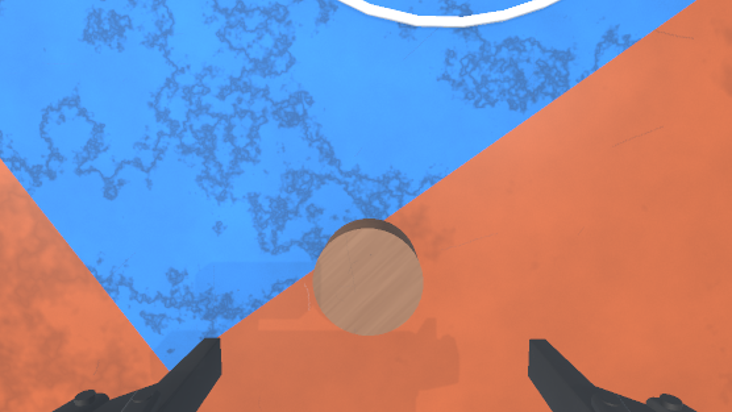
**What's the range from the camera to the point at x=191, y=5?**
216 millimetres

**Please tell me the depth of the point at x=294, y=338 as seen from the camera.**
243 millimetres

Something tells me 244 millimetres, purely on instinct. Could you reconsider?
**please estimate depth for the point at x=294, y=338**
243 millimetres

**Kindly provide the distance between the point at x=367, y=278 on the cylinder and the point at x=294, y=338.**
76 millimetres

